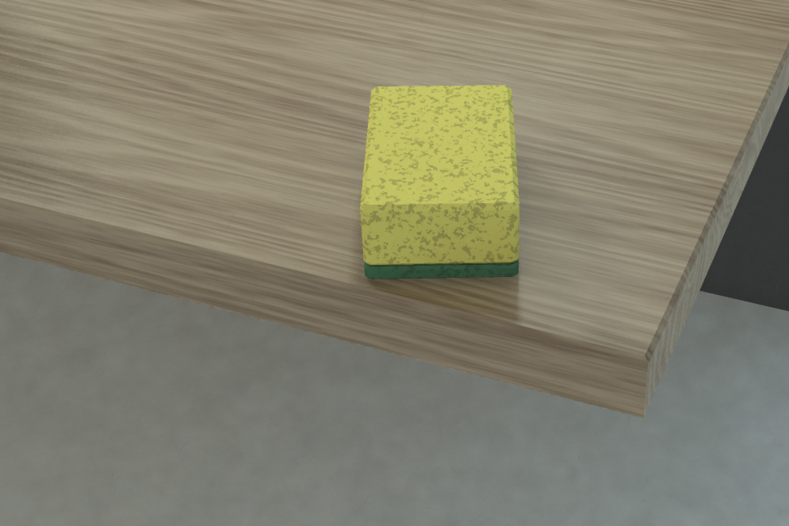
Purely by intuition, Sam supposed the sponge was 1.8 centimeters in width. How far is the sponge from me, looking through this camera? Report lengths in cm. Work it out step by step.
Real size ≈ 5.9 cm
Opposite edges: (363, 183), (517, 180)
Size in the image = √((517 − 363)² + (183 − 180)²) = 154 px
Focal length ≈ 1410 px
Depth = focal length × real size / size in the image = 1410 × 5.9 / 154 = 54.0 cm
